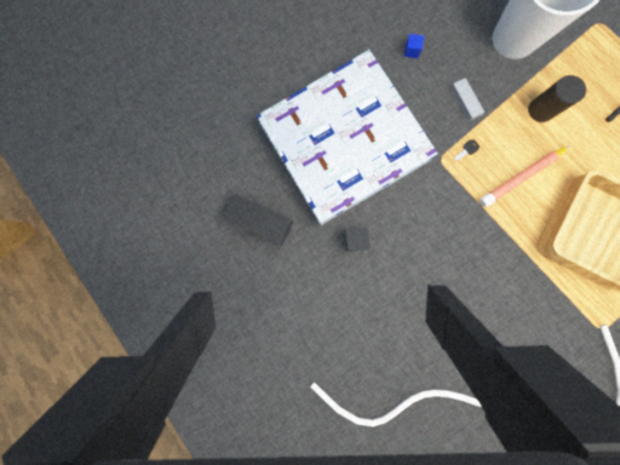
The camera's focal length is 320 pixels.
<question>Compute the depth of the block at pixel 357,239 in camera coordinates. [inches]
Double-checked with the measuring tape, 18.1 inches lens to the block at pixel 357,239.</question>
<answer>18.1 inches</answer>
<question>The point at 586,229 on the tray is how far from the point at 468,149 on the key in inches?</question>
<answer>about 8.2 inches</answer>
